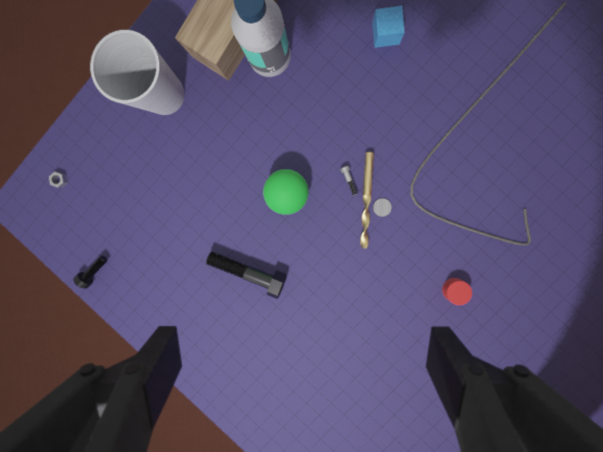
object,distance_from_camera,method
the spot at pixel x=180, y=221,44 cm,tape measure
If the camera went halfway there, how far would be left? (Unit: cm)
22 cm
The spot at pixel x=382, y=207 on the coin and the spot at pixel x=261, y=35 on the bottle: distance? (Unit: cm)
22 cm
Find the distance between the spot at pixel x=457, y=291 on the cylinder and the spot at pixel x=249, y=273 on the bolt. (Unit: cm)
23.4 cm
